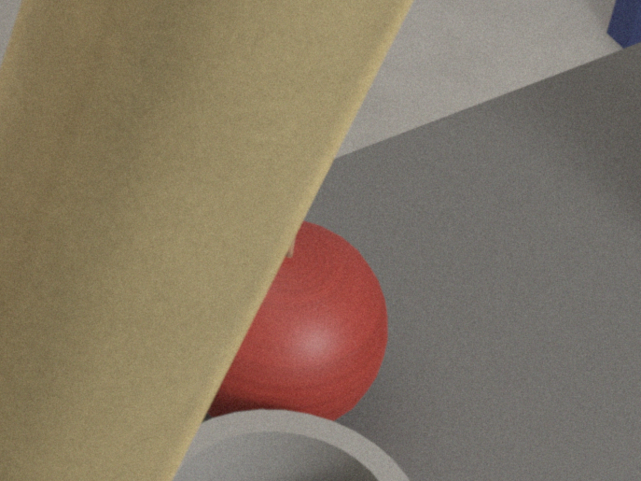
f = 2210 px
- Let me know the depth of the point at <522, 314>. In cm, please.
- 84.9 centimeters
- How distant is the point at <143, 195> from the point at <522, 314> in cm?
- 49.5 centimeters
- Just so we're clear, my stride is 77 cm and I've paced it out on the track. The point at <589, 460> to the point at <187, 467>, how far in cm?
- 16.3 centimeters
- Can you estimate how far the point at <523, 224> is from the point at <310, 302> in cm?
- 16.5 centimeters
